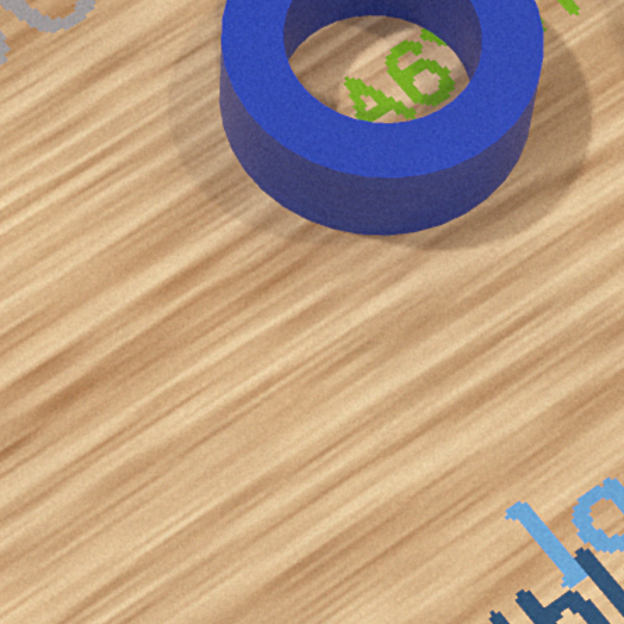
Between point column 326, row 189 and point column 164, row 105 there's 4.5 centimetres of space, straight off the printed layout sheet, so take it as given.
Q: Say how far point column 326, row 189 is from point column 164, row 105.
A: 4.5 centimetres.
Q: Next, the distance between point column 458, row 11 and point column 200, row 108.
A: 5.6 centimetres.
